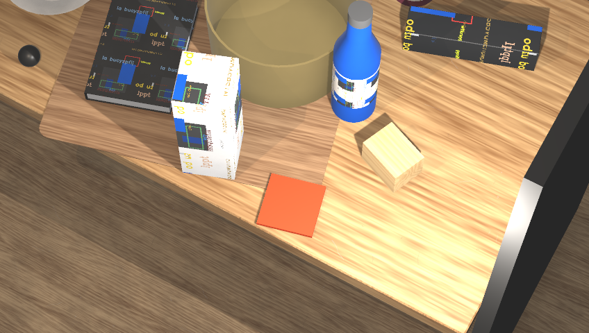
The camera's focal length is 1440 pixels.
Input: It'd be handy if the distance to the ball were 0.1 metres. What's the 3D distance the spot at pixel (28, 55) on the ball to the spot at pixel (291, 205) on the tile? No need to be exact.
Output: 0.4 metres
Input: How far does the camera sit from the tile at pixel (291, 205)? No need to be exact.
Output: 1.9 metres
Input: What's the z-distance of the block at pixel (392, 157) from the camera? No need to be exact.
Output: 1.8 metres
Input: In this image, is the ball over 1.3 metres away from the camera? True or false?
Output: true
